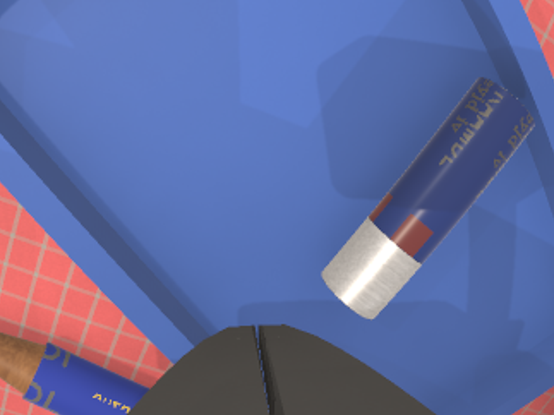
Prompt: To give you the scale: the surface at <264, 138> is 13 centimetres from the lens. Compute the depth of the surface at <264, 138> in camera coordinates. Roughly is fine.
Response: 13 centimetres

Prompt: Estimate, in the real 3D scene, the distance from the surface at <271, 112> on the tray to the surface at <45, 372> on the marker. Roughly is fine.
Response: 9 centimetres

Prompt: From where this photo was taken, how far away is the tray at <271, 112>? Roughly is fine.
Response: 13 centimetres

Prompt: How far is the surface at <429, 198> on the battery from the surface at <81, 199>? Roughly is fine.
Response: 9 centimetres

